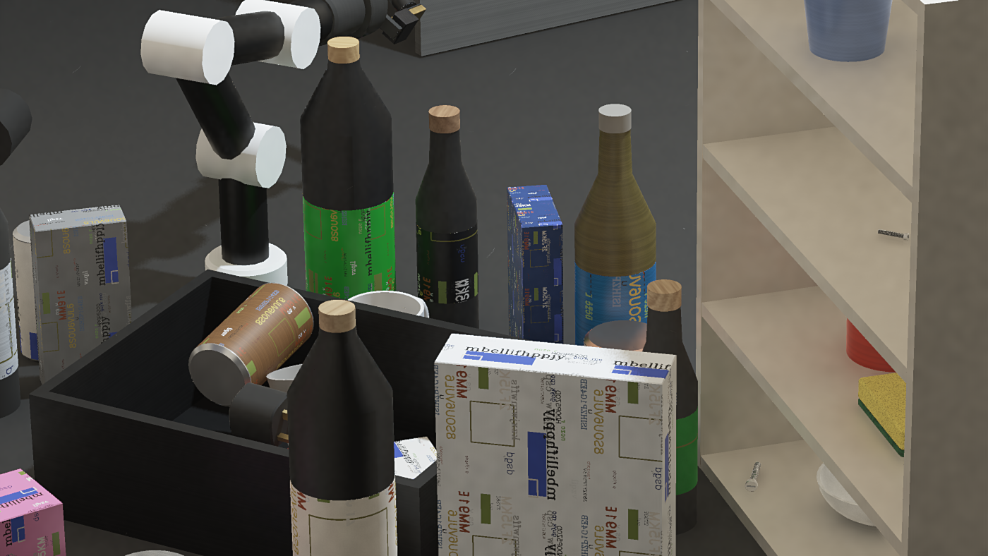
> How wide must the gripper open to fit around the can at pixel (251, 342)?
6 cm
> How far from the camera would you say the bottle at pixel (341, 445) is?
338 cm
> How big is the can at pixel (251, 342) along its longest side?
13 cm
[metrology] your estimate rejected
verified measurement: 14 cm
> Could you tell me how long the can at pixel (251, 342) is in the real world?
14 cm
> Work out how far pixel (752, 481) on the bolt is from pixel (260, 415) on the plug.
48 cm
